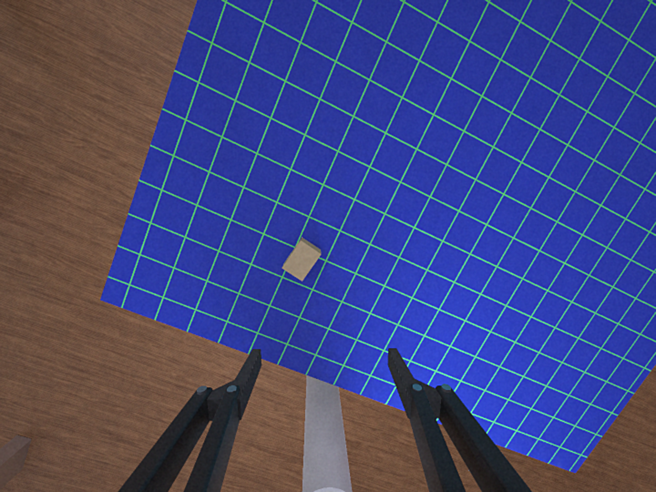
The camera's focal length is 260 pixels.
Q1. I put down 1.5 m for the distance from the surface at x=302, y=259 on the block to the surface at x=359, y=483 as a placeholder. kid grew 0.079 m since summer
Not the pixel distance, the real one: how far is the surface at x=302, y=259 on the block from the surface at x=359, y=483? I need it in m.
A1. 1.996 m

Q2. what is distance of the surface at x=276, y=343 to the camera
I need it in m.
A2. 0.396 m

